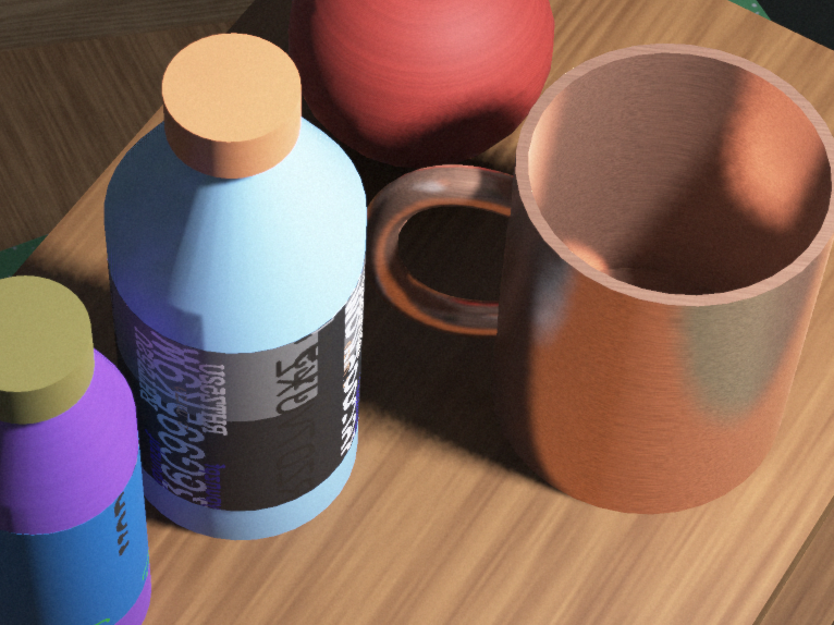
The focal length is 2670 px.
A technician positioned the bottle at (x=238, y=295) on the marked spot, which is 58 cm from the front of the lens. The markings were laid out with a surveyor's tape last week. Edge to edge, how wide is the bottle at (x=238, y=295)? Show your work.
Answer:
Depth = 58.0 cm (your figure)
Opposite edges: (110, 286), (363, 286)
Span in pixels = 363 - 110 = 253 px
Actual span = depth * span in pixels / focal length = 58.0 * 253 / 2670 = 5.5 cm
